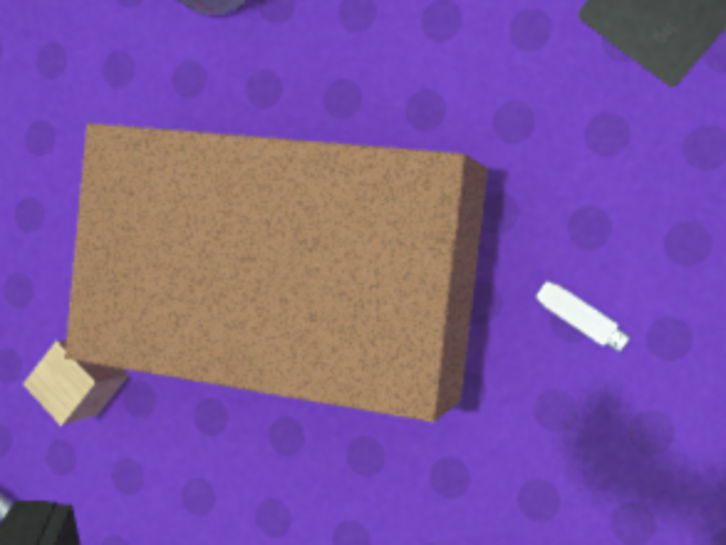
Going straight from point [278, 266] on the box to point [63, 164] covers 17 centimetres.
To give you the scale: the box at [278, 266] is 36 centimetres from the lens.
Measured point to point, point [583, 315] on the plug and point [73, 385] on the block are 24 centimetres apart.
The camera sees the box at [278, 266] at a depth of 36 centimetres.
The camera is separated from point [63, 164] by 46 centimetres.
